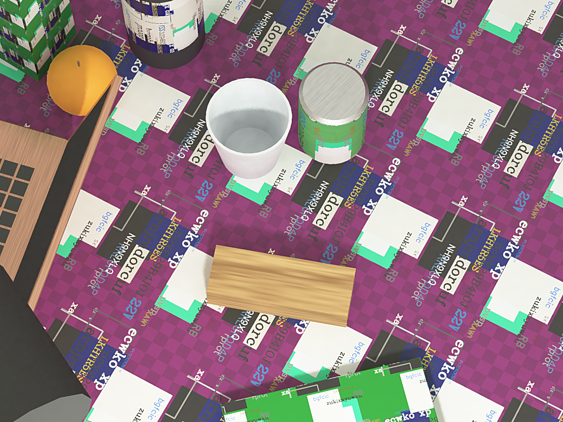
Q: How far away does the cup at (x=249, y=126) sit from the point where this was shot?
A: around 2.03 meters
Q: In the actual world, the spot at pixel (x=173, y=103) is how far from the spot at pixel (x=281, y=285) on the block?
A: around 0.26 meters
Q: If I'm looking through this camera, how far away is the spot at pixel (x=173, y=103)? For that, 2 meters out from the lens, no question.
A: 2 meters
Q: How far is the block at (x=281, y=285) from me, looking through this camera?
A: around 1.88 meters
